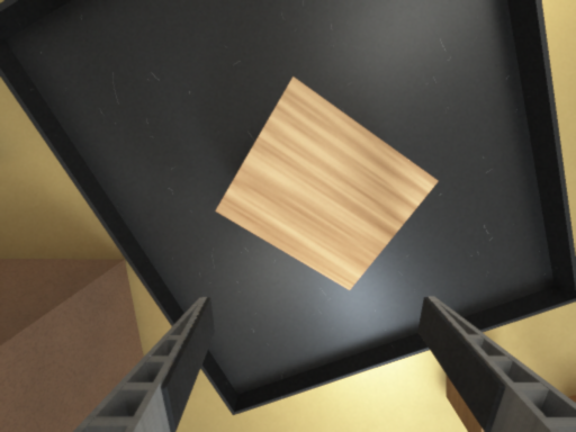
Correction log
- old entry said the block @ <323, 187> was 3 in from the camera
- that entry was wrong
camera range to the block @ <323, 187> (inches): 4
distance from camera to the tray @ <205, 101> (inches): 5
